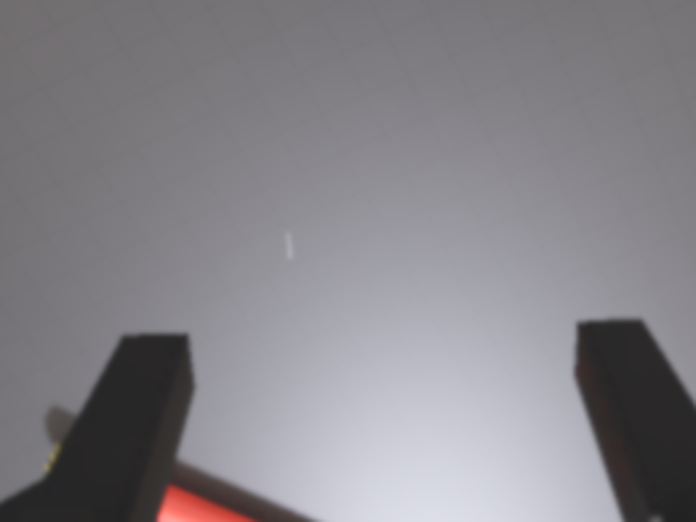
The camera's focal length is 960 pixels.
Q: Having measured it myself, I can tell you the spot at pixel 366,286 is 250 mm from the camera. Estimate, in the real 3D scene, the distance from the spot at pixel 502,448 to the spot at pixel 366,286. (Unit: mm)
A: 66
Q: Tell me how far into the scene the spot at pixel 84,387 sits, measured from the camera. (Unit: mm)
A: 272
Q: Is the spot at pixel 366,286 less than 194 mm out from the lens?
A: No.
